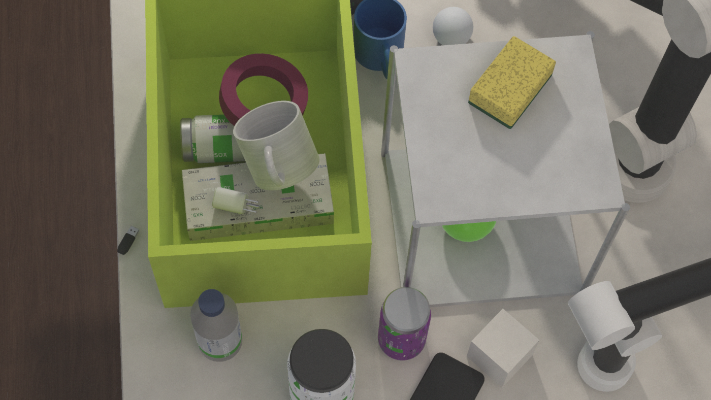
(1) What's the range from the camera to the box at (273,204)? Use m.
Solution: 1.69
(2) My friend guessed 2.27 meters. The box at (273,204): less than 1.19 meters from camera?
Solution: No
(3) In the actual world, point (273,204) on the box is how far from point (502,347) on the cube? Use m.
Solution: 0.35
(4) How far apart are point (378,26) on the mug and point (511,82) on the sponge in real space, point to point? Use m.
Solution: 0.41
